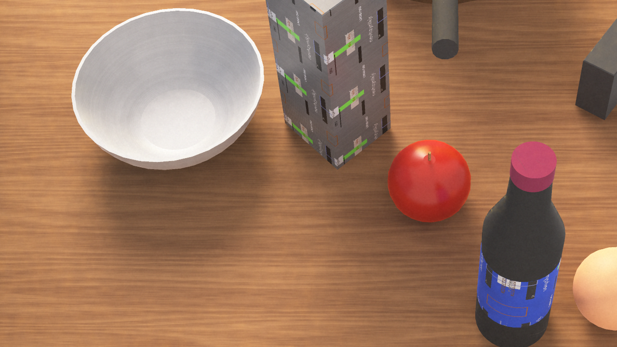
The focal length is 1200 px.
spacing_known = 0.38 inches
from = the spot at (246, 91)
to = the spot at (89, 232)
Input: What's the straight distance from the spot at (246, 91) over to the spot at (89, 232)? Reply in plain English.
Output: I think there's been a mix-up: it looks like 7.6 inches, not 0.38 inches.
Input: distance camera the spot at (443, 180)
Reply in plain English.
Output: That's 39.3 inches.
